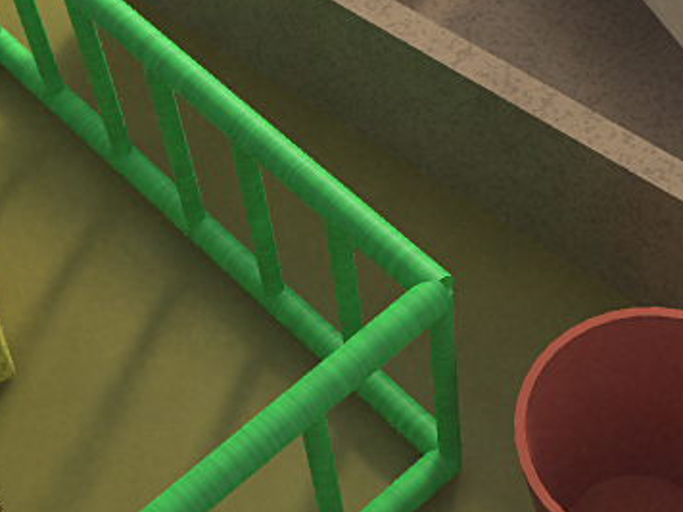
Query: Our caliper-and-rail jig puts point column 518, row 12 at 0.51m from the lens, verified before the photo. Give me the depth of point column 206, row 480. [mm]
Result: 330
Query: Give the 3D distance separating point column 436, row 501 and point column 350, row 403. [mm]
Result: 37
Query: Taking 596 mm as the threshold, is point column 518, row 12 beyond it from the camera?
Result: No.
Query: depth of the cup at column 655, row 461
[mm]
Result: 410
